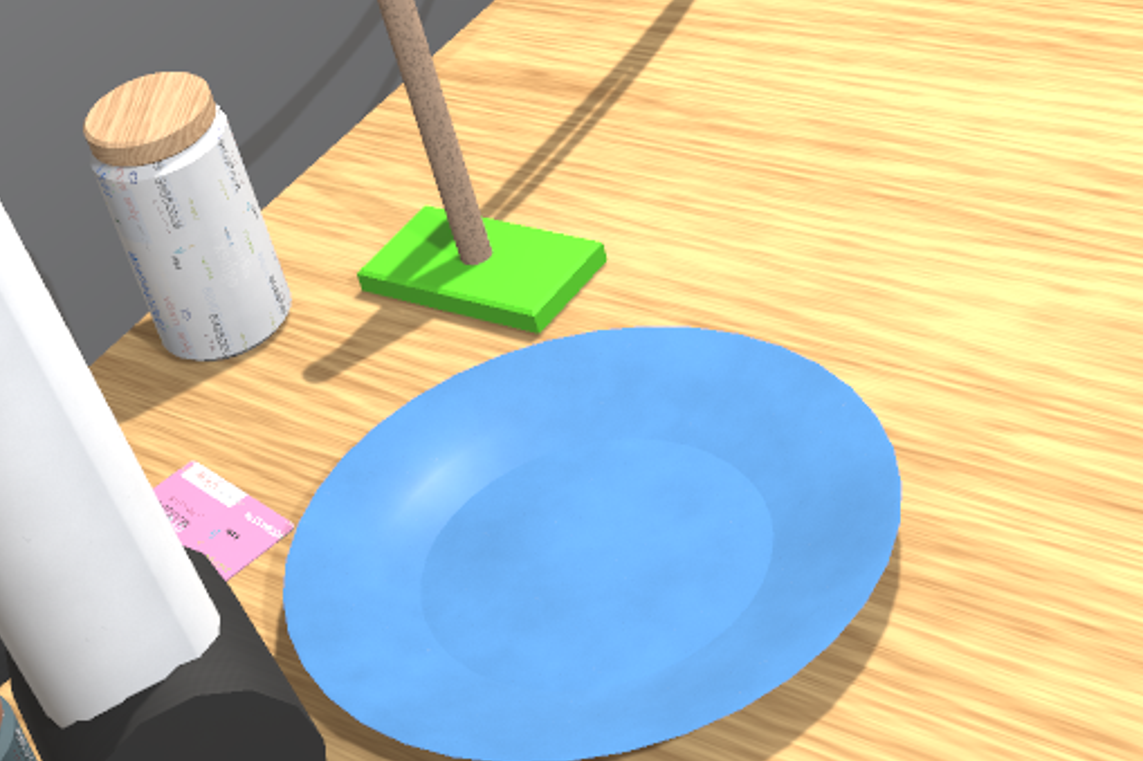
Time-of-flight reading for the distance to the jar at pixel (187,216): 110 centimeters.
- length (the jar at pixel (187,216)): 13 centimeters
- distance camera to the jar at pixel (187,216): 110 centimeters
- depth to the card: 105 centimeters
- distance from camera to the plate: 96 centimeters
